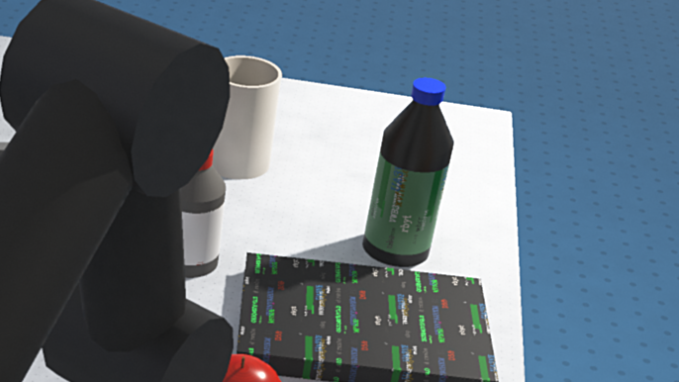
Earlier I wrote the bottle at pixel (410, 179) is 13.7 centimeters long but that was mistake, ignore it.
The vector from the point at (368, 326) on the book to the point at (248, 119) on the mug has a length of 29.9 centimeters.
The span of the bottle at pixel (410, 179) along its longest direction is 19 centimeters.
